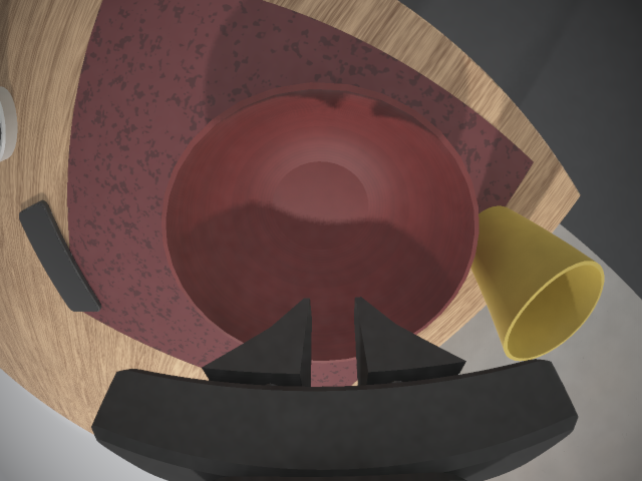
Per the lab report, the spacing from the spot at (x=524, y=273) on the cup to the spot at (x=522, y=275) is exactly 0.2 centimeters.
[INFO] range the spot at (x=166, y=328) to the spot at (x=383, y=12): 42.2 centimeters.
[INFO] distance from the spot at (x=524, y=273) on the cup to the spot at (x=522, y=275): 0.2 centimeters.
